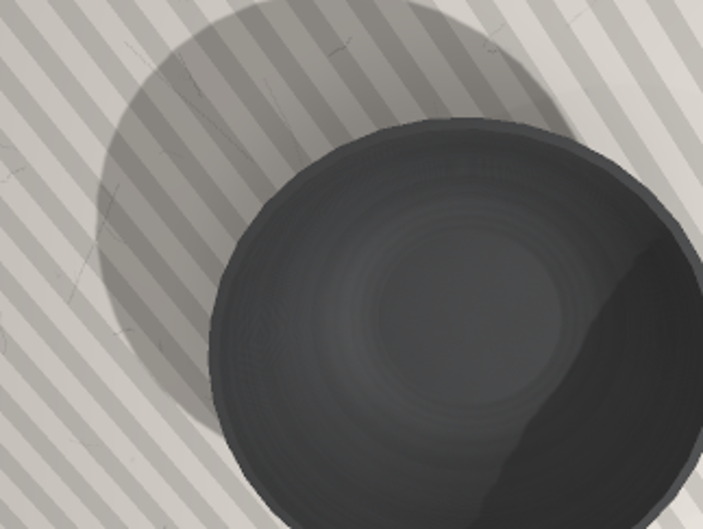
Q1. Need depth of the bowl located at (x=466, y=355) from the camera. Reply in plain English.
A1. The camera sees the bowl located at (x=466, y=355) at a depth of 36.3 centimeters.

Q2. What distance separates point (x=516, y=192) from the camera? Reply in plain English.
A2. Point (x=516, y=192) has a depth from the camera of 33.9 centimeters.

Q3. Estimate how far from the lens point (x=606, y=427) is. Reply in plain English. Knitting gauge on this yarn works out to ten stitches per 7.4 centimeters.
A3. The depth of point (x=606, y=427) is 35 centimeters.

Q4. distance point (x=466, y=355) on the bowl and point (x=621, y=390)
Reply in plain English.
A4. The straight-line distance between point (x=466, y=355) on the bowl and point (x=621, y=390) is 5 centimeters.

